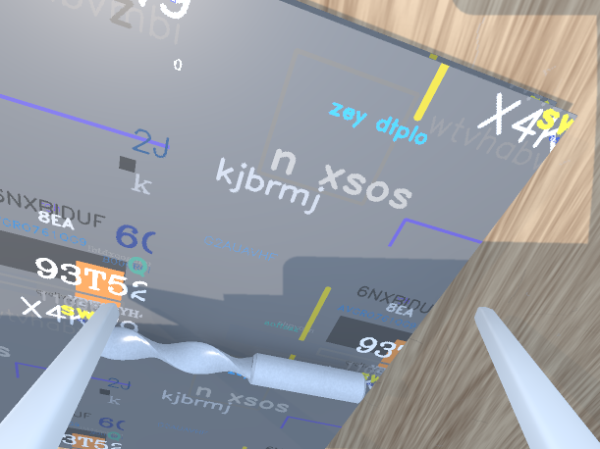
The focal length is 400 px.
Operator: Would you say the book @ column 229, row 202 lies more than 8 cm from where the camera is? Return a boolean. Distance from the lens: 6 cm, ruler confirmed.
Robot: False
